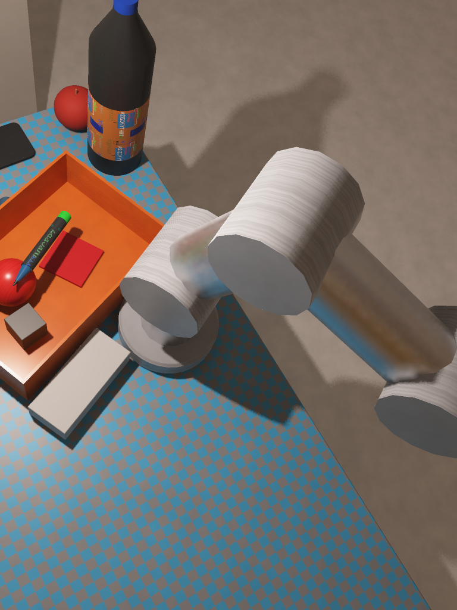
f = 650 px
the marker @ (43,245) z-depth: 0.9 m
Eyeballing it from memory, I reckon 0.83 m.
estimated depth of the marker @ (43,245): 0.9 m
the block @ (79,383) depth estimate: 0.87 m
